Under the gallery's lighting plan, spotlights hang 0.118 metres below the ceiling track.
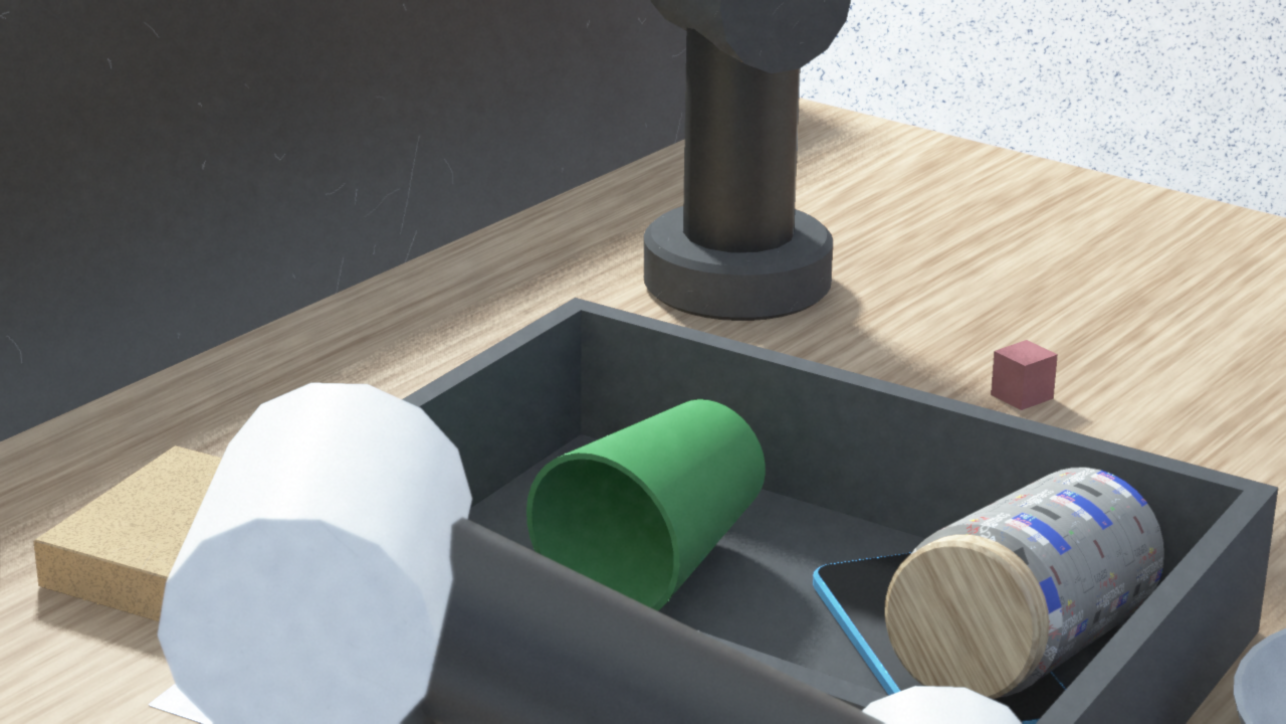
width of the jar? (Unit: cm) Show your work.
Distance ≈ 99.9 cm
Endpoints: (977, 512), (1072, 656)
Size in the image = √((1072 - 977)² + (656 - 512)²) = 173 px
Focal length ≈ 2420 px
True size = distance × size in the image / focal length = 99.9 × 173 / 2420 = 7.1 cm
